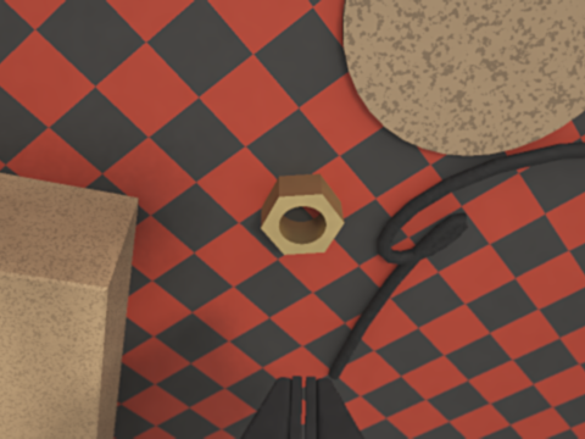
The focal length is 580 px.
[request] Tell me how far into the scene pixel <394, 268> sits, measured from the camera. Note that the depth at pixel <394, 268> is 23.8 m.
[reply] It looks closer to 23.8cm, so I'd double-check that 23.8 m.
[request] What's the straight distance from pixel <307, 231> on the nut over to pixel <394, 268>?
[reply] about 4.4cm
